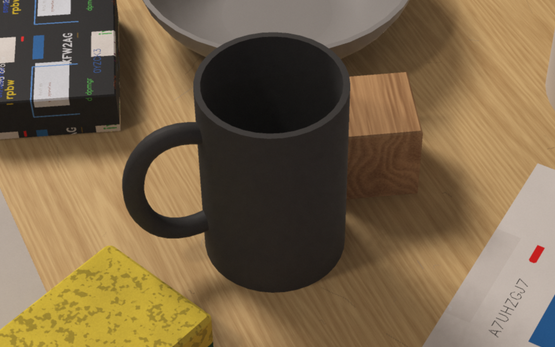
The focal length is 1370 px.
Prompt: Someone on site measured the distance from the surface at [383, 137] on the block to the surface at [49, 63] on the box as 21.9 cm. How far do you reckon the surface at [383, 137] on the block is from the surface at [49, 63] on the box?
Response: 21.9 cm

